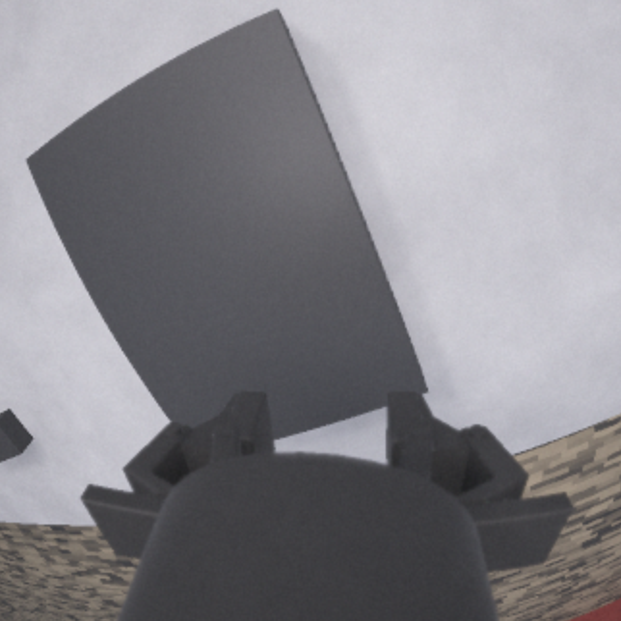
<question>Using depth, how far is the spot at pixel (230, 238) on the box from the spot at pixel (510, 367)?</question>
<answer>174mm</answer>
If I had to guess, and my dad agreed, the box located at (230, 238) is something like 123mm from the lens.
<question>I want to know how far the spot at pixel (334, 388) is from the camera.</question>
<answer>212mm</answer>
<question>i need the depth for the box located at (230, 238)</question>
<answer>182mm</answer>
